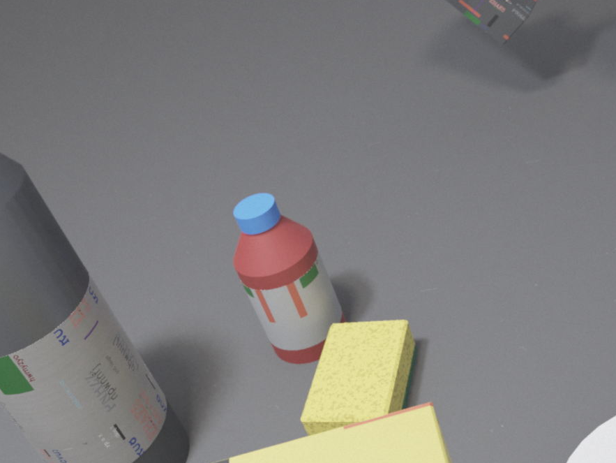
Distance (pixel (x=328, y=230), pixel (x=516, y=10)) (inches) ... 10.2
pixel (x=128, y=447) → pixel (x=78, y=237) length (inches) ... 16.2
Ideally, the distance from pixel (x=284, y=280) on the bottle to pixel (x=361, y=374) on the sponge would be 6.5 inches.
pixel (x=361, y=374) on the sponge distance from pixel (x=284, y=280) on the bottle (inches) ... 3.3
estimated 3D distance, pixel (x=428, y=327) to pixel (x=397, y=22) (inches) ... 23.9
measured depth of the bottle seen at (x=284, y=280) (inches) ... 21.4
